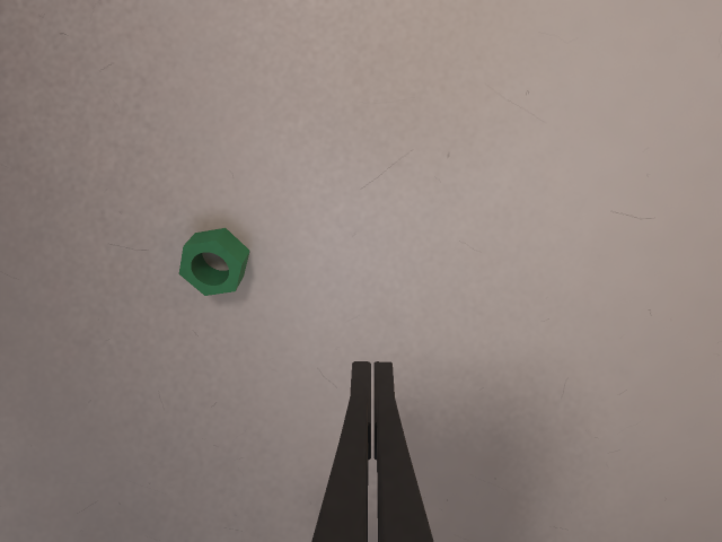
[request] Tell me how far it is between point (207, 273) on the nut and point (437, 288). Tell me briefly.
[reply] Roughly 10.7 centimetres.
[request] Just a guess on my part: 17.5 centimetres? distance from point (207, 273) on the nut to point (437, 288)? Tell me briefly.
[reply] 10.7 centimetres
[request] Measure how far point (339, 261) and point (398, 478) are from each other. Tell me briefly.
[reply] 12.8 centimetres or so.
